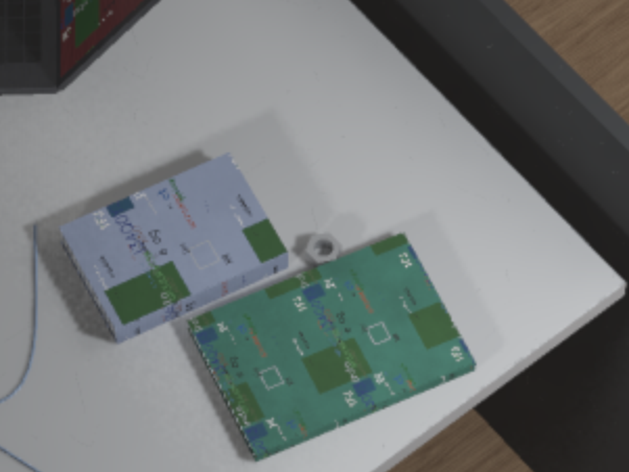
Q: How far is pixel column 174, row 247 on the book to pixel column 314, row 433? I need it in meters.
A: About 0.24 m.
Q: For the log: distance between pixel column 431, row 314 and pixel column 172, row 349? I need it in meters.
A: About 0.26 m.
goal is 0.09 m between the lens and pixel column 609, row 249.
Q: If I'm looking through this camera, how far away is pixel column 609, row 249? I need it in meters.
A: About 4.14 m.
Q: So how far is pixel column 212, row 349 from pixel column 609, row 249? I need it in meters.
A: About 0.45 m.
